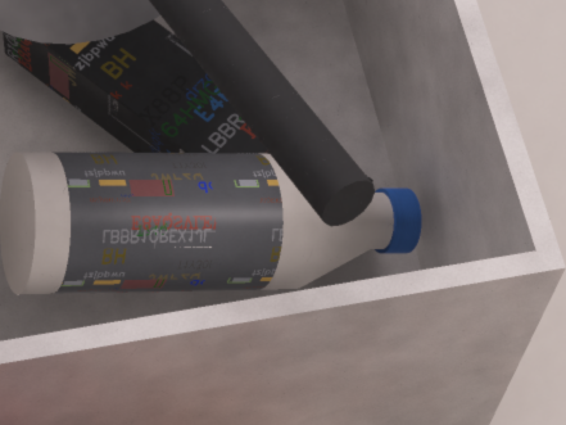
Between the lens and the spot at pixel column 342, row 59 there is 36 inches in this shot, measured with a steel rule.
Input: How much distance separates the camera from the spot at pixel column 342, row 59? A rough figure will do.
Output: 36 inches
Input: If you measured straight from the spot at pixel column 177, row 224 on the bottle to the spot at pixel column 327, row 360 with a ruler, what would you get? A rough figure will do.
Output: Around 3 inches
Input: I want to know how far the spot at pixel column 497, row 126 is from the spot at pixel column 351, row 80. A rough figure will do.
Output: Around 8 inches
